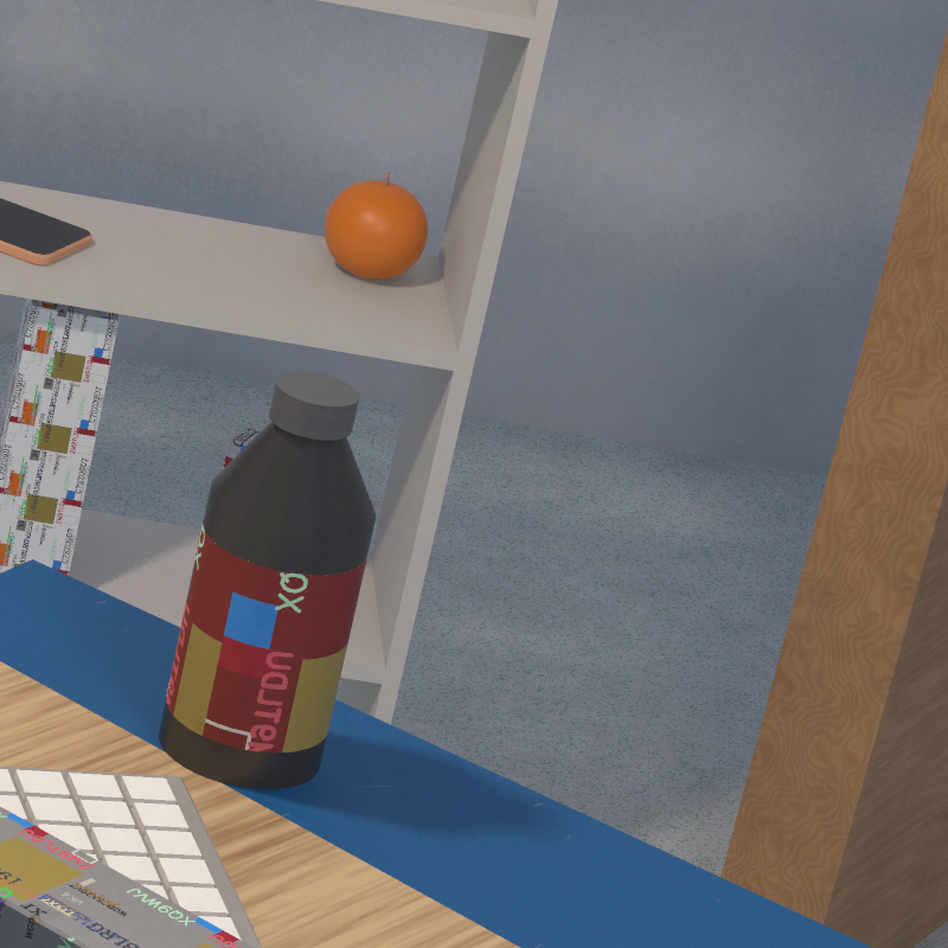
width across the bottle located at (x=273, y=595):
0.06 metres
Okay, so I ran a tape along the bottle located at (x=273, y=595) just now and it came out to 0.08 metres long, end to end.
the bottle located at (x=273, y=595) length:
0.08 metres
